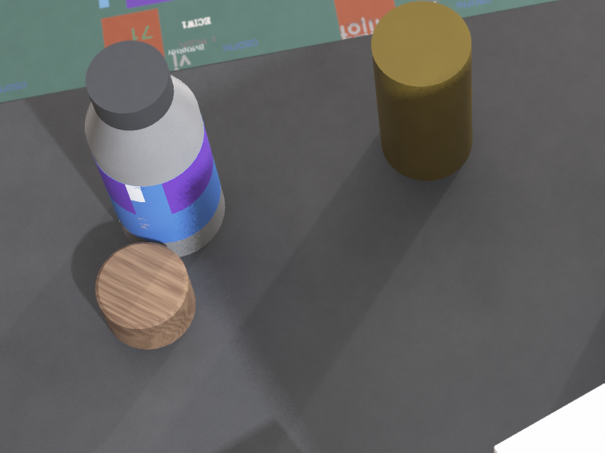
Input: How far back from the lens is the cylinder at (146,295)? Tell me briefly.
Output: 698 millimeters, roughly.
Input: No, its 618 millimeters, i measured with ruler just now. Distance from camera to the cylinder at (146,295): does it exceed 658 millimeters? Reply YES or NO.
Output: NO
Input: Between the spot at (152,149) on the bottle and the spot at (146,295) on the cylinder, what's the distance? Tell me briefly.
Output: Straight line: 62 millimeters.
